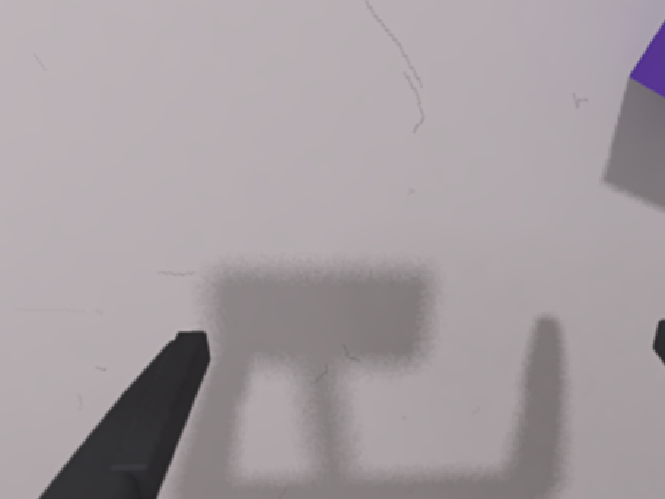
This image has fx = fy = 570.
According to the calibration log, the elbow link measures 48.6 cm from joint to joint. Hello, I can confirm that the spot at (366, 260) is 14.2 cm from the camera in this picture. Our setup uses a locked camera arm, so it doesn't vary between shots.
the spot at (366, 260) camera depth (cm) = 14.2
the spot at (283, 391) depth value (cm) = 16.5
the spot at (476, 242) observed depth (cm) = 13.8
